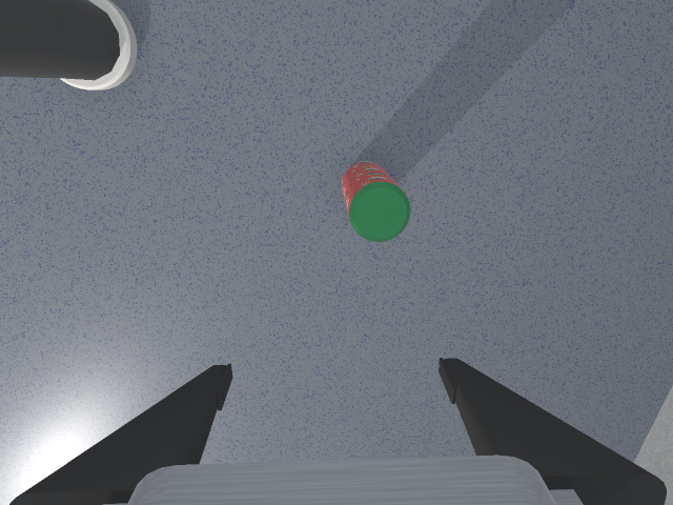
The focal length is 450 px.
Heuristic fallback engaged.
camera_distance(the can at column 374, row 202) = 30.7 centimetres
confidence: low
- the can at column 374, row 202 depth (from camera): 37.9 centimetres
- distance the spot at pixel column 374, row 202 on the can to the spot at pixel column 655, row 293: 42.6 centimetres
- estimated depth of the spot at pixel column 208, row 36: 45.3 centimetres
